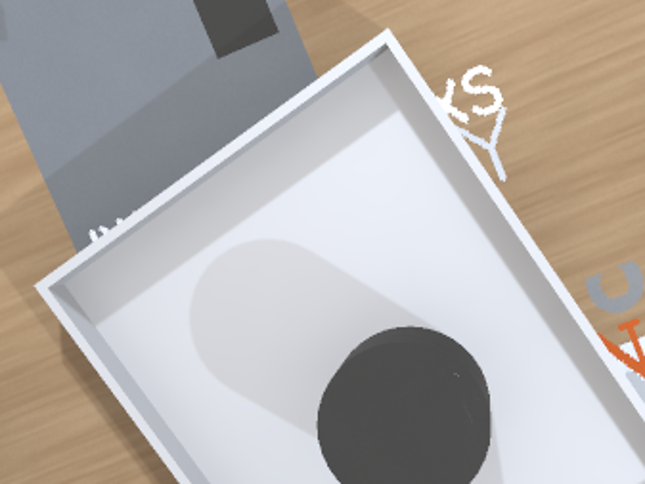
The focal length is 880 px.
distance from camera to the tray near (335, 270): 222 mm
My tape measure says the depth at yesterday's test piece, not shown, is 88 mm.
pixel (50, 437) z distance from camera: 243 mm
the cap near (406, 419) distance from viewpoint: 201 mm
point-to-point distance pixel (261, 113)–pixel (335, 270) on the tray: 43 mm
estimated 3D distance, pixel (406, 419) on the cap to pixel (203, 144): 86 mm
